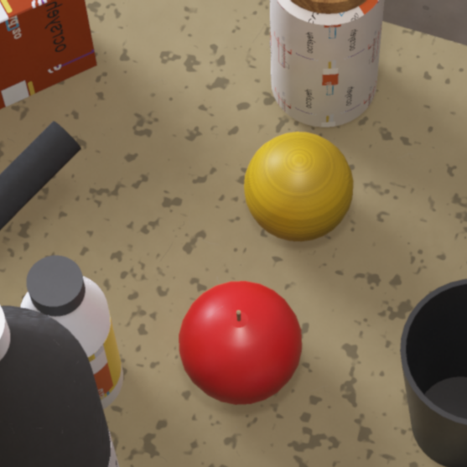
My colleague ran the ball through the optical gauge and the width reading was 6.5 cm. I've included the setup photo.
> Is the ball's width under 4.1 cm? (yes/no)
no
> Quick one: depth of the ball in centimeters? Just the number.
101.4
